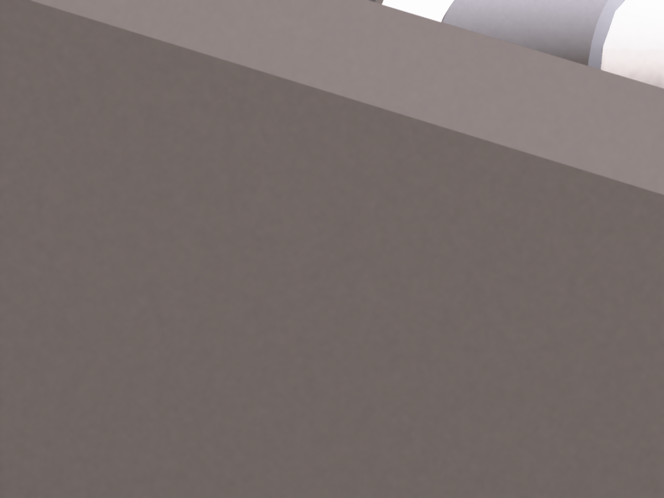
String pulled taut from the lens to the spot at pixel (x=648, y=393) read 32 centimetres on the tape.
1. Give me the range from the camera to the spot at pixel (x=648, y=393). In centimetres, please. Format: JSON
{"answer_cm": 32}
